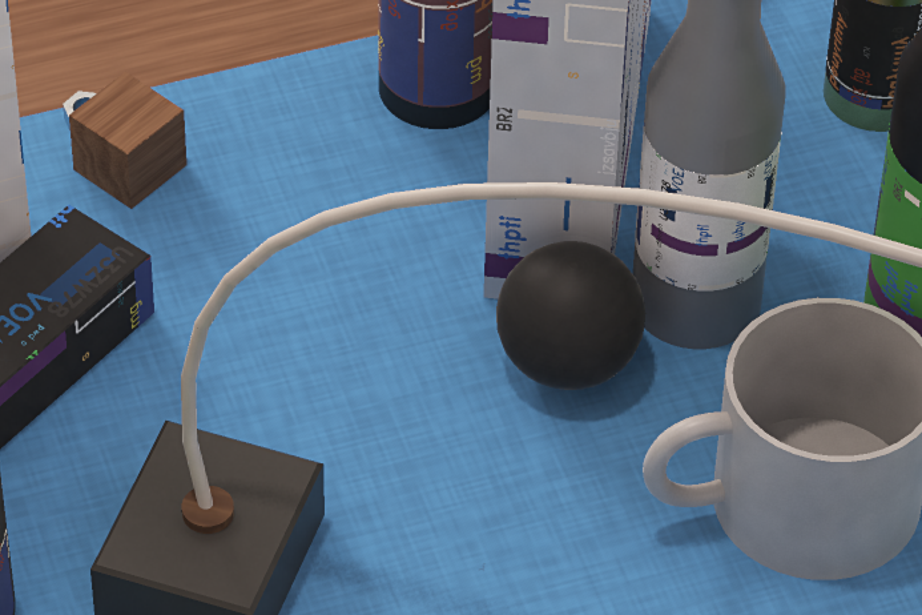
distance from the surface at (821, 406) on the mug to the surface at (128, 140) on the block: 1.1 feet
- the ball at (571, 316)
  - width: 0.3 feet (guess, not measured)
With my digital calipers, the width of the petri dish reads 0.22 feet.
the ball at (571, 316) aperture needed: 0.2 feet
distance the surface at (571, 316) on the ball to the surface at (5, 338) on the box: 0.8 feet
